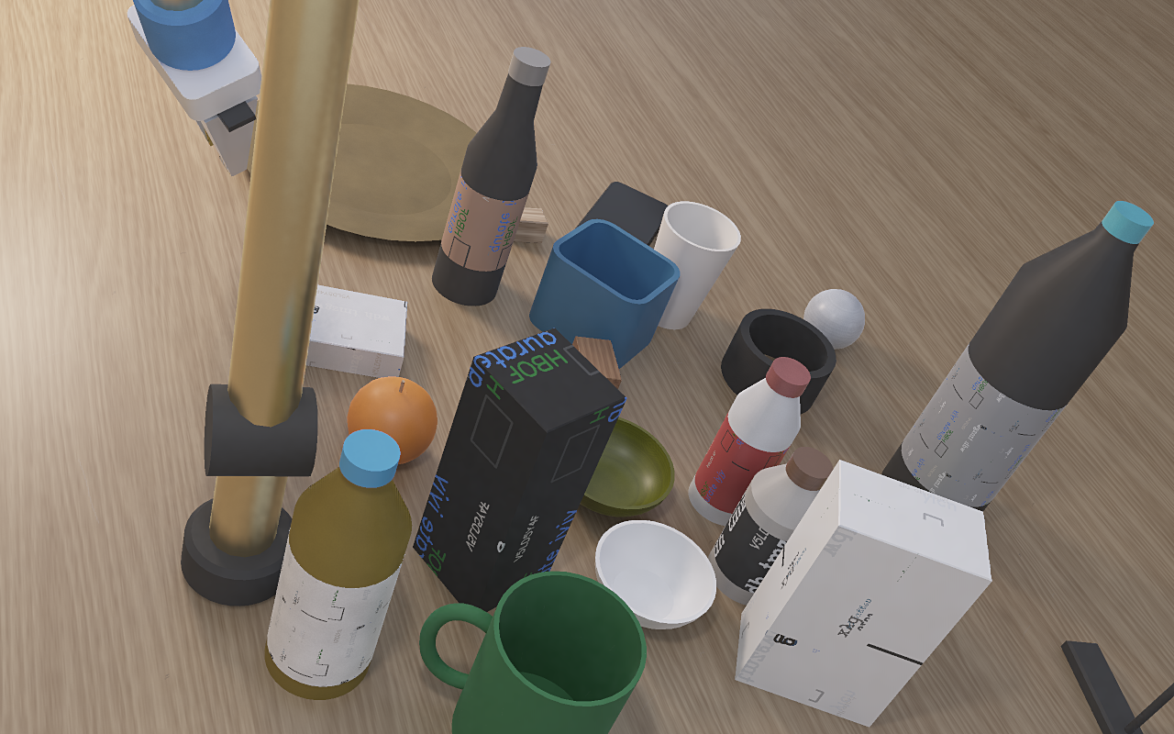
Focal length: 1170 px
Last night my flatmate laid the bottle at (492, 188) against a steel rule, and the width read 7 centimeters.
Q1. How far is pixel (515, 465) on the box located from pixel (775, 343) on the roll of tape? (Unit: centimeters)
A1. 56 centimeters

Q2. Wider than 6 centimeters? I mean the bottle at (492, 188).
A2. yep

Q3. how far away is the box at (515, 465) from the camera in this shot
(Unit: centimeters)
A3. 85 centimeters

